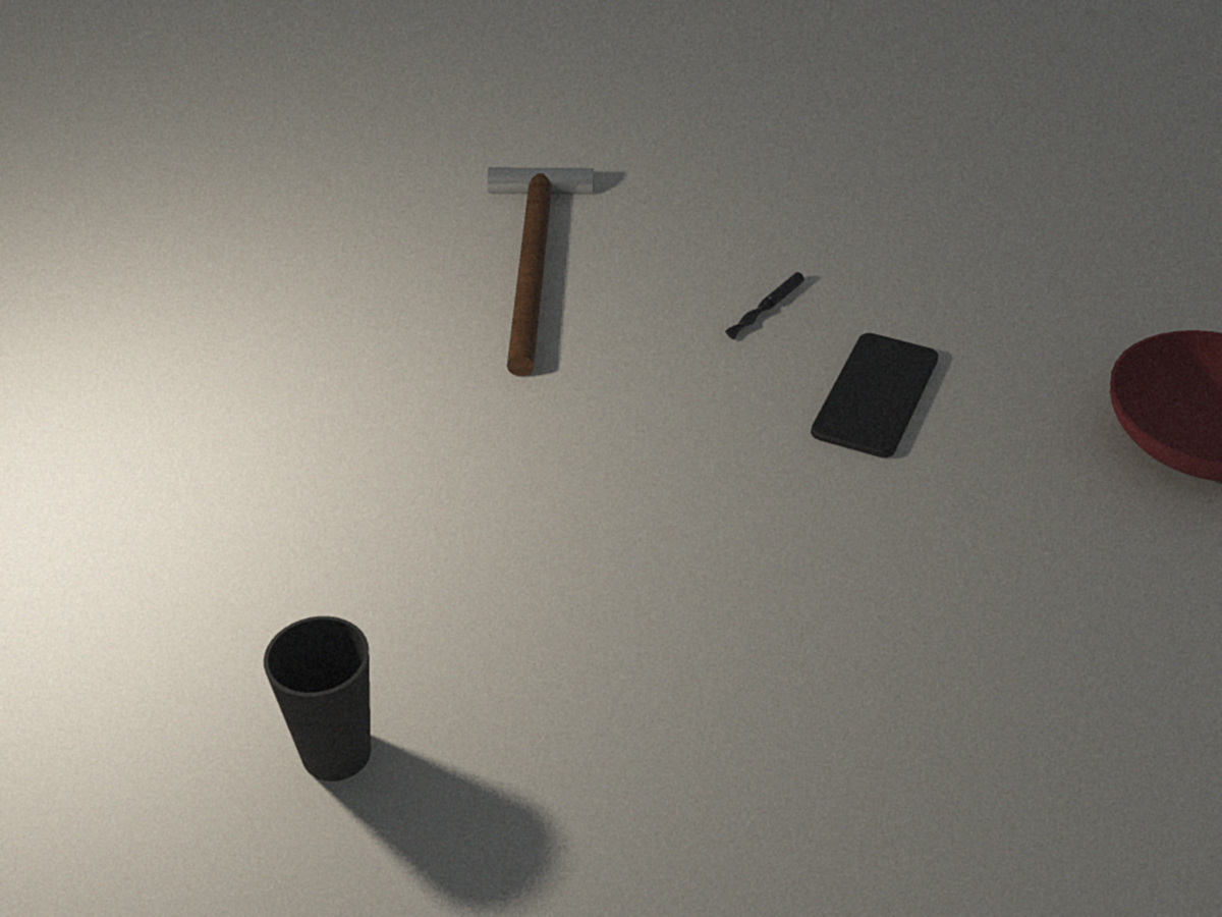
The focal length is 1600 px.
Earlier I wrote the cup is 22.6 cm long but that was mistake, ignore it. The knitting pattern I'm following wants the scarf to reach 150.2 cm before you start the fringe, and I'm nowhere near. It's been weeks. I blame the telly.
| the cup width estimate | 6.3 cm |
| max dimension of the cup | 11.8 cm |
